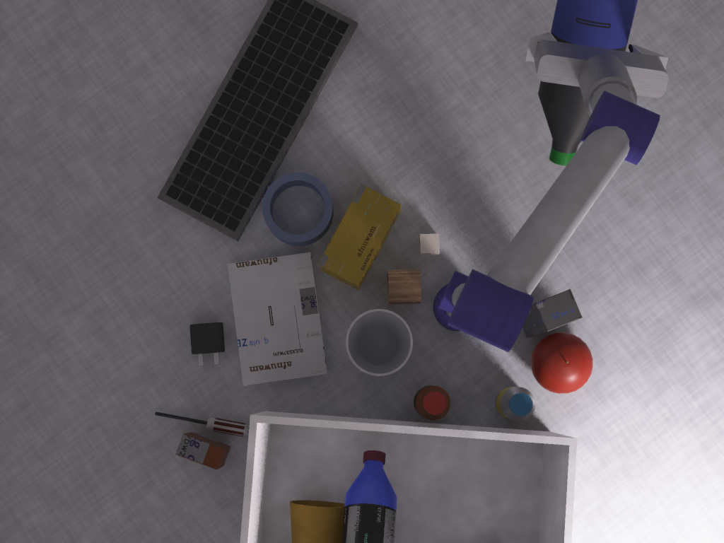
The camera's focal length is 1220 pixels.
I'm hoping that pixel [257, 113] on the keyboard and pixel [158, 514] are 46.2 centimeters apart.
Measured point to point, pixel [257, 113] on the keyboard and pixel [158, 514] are 58 centimeters apart.
